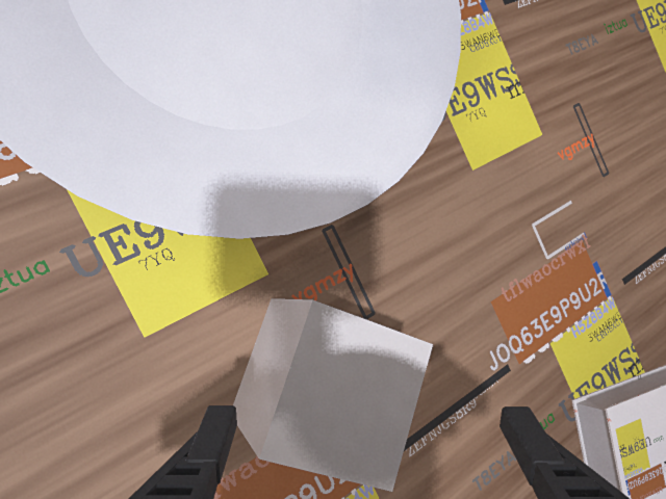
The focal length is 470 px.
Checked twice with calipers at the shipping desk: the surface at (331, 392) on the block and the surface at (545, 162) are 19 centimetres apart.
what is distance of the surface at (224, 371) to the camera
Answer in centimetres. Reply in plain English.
18.9 centimetres.

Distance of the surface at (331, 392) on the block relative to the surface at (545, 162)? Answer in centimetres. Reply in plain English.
I'll go with the given 19 centimetres.

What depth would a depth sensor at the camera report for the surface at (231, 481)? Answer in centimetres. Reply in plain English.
18.6 centimetres from the camera.

